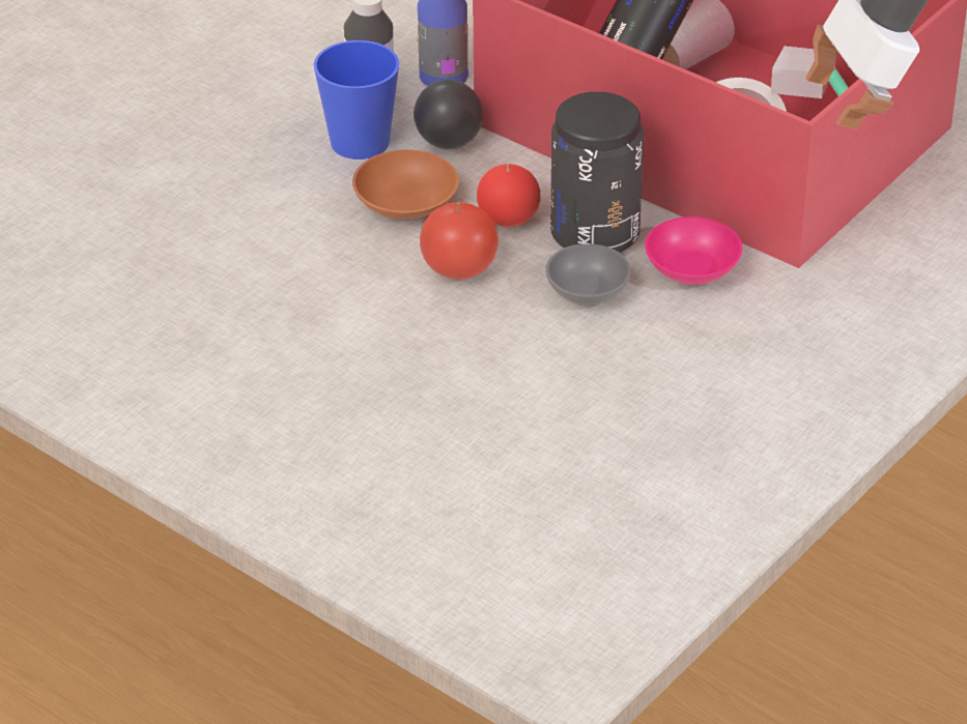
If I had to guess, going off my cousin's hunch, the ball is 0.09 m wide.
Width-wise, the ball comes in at 0.07 m.
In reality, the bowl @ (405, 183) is 0.1 m wide.
